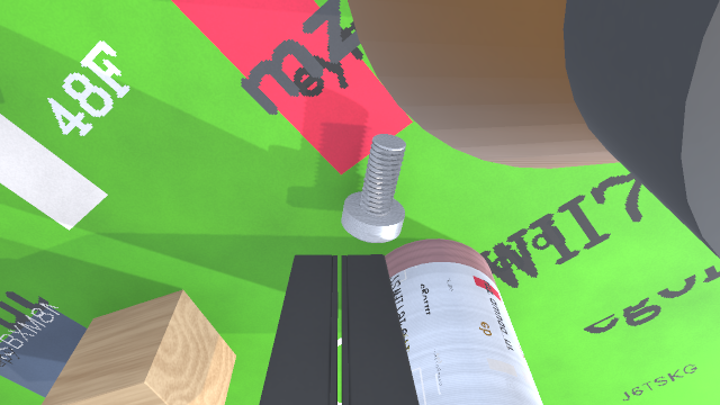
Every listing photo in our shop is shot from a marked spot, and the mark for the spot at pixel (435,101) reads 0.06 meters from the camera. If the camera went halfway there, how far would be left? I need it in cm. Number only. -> 3
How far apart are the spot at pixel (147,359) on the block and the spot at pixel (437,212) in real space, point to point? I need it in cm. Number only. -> 13.7
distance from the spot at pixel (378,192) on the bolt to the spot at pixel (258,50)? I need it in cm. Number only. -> 6.8
